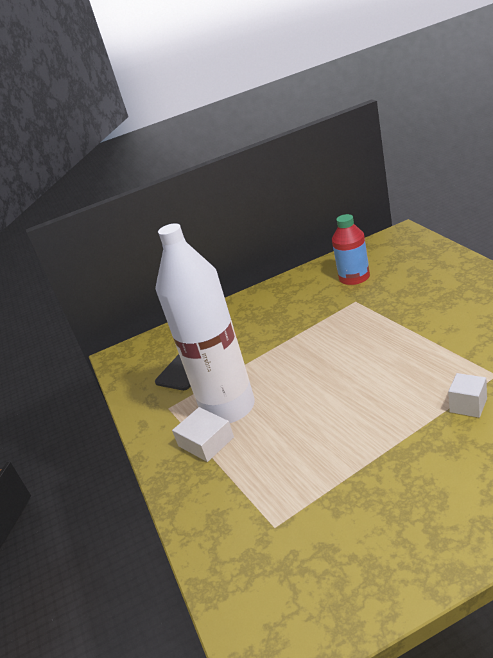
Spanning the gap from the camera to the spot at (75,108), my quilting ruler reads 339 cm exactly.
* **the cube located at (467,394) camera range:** 61 cm
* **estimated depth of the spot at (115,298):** 93 cm
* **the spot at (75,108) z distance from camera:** 339 cm
